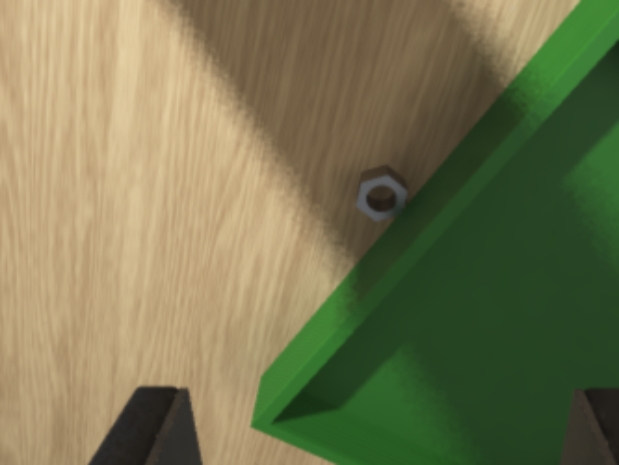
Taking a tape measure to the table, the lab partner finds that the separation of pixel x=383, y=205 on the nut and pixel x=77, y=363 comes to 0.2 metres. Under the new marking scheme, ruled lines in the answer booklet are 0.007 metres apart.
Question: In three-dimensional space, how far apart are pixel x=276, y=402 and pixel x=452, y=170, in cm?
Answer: 14.9 cm

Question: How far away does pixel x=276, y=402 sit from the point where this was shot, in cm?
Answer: 28.5 cm

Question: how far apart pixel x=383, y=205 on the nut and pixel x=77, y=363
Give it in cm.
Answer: 20 cm

